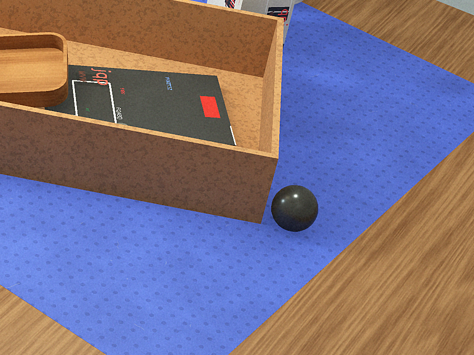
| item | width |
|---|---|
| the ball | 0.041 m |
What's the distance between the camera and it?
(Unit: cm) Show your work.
Actual size = 4.1 cm (from the question)
Edge pixels: (271, 208), (318, 208)
Size in the image = 318 − 271 = 47 px
Focal length ≈ 1310 px
Depth = focal length × actual size ÷ size in the image = 1310 × 4.1 ÷ 47 = 114.3 cm
